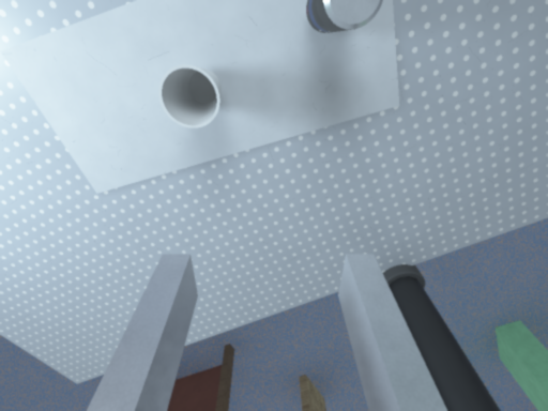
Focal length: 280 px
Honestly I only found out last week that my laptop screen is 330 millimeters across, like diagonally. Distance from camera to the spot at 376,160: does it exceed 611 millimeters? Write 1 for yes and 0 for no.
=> 0
